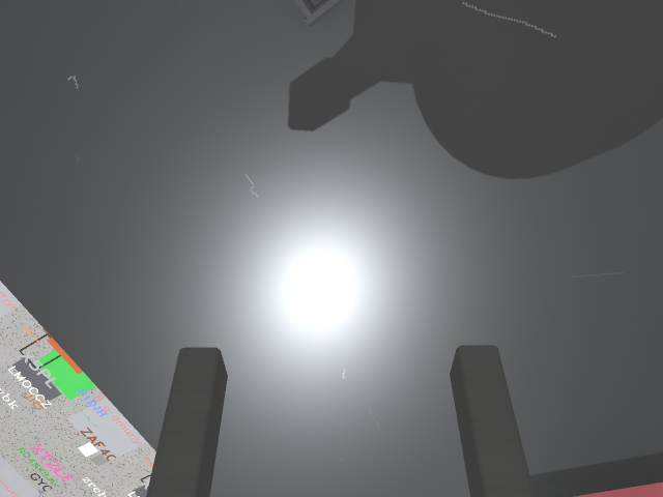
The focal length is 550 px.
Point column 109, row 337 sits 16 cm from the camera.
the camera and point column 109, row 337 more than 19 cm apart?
No.

